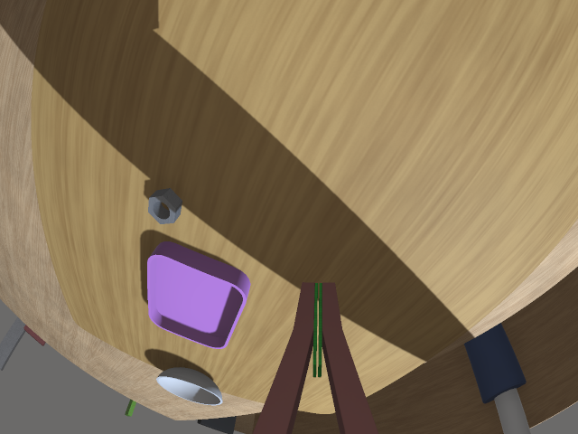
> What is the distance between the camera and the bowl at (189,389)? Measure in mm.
Approx. 322 millimeters.
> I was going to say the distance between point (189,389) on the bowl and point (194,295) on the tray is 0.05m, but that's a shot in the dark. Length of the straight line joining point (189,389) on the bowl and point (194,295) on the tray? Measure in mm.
Approx. 232 millimeters.
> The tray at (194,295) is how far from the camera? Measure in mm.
Approx. 205 millimeters.
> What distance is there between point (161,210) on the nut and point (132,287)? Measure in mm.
Approx. 110 millimeters.
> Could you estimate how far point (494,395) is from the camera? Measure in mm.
Approx. 288 millimeters.
